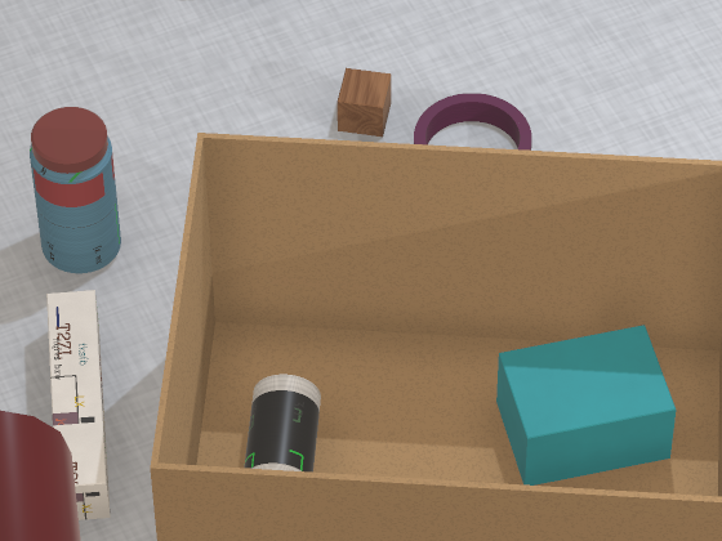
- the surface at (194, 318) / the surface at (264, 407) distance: 10 cm.
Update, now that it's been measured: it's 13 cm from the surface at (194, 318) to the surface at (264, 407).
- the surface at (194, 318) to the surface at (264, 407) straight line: 13 cm.
